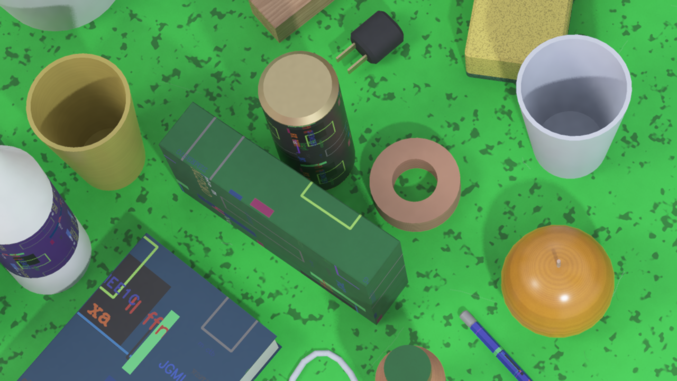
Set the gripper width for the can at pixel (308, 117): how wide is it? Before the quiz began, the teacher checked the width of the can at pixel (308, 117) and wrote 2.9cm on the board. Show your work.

Real size: about 2.9 cm (from the question)
There's nothing to calculate: the width is 2.9 cm.
